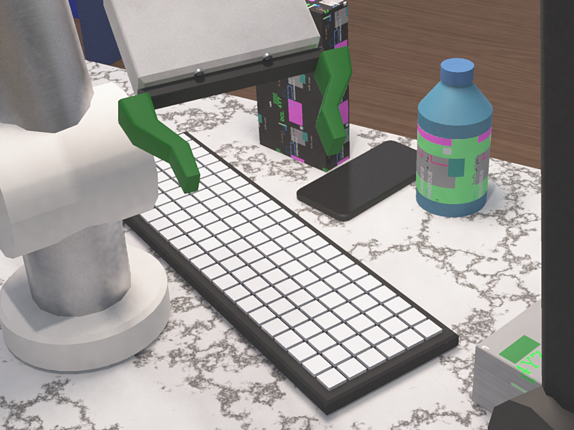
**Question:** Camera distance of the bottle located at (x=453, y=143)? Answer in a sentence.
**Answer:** It's 36.6 inches away.

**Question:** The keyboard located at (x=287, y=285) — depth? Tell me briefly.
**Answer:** Around 34.2 inches.

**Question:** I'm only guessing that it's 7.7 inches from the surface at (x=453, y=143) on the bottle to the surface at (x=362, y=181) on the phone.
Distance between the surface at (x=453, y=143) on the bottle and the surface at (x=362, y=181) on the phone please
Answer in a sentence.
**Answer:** It's about 4.8 inches.

